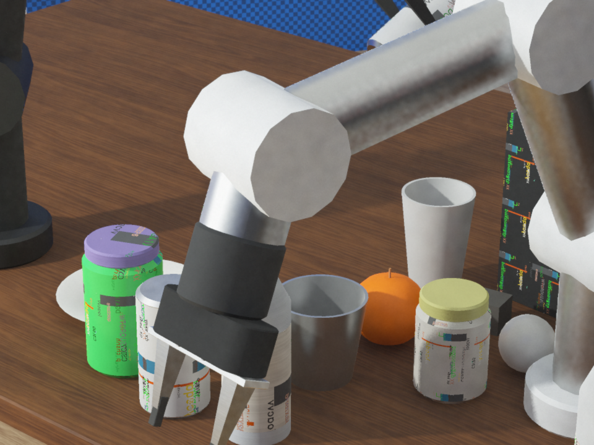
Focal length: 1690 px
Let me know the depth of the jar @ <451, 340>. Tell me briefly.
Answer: 1.56m.
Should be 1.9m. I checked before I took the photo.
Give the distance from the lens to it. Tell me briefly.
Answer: 1.9m from the camera.
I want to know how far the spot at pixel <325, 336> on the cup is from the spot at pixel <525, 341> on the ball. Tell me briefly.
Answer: Straight line: 0.24m.
